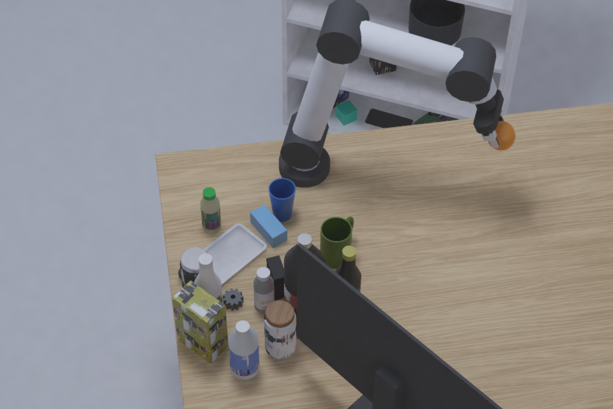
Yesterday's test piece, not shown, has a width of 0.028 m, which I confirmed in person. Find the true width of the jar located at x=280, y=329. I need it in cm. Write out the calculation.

Distance from the camera ≈ 290.5 cm
Opposite edges: (264, 329), (295, 329)
Size in pixels = 295 - 264 = 31 px
Focal length ≈ 1340 px
Real size = distance from the camera · size in pixels / focal length = 290.5 · 31 / 1340 = 6.7 cm
